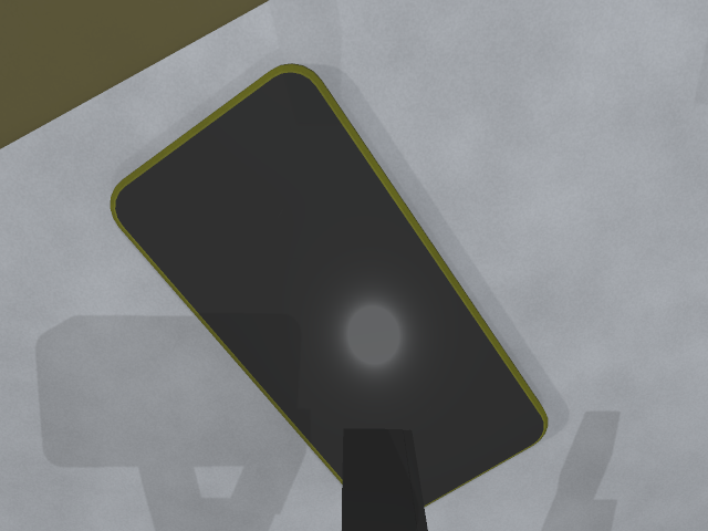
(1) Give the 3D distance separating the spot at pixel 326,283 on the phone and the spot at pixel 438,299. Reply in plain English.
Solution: Going straight from the spot at pixel 326,283 on the phone to the spot at pixel 438,299 covers 35 mm.
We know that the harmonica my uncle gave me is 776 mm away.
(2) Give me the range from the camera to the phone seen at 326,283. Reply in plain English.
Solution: The camera is separated from the phone seen at 326,283 by 190 mm.
